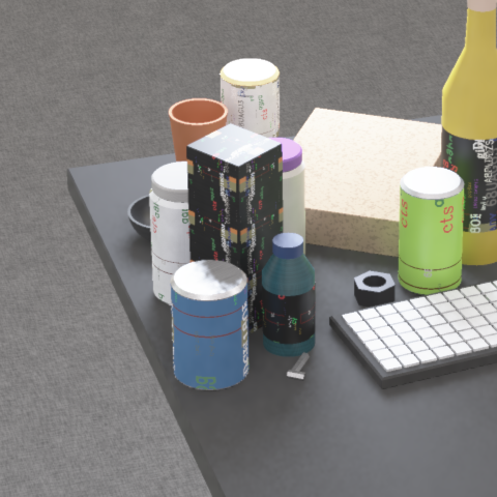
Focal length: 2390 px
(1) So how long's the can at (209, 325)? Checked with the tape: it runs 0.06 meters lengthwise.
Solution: 0.06 meters.
